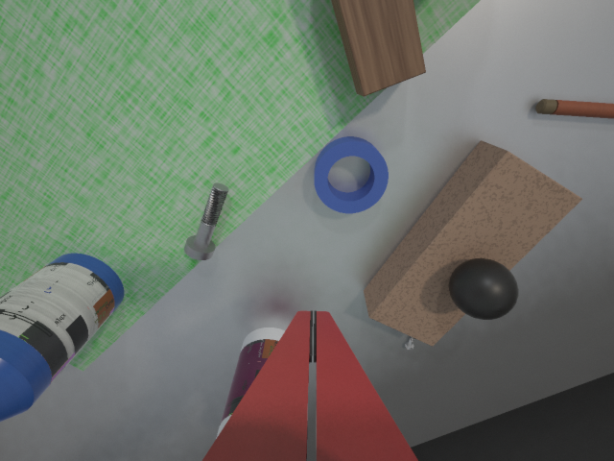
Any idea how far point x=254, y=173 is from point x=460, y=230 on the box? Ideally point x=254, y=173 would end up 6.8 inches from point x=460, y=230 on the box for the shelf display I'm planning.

5.9 inches.

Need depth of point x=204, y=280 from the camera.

10.9 inches.

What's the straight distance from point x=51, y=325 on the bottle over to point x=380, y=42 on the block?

10.7 inches.

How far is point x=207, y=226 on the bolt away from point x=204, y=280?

2.7 inches.

